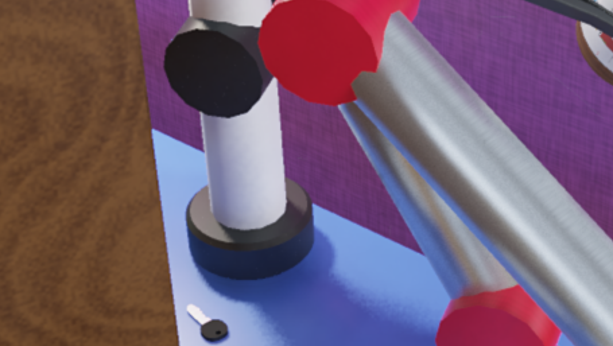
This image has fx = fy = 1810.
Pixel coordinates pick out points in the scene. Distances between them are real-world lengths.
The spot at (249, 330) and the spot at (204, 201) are 11.8 cm apart.
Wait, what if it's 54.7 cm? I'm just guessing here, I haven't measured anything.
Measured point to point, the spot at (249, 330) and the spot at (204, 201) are 11.8 cm apart.
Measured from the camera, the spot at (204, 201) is 134.8 cm away.
